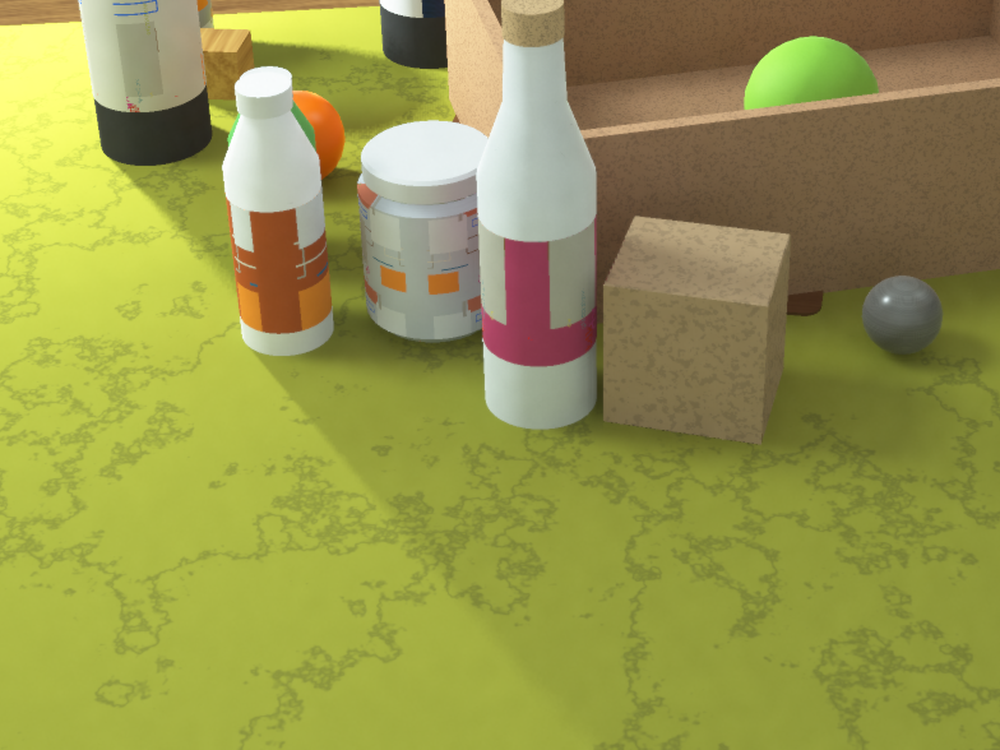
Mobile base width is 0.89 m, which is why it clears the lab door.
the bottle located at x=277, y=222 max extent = 0.162 m
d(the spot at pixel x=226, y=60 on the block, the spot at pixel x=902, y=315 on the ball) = 0.531 m
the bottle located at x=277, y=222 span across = 0.051 m
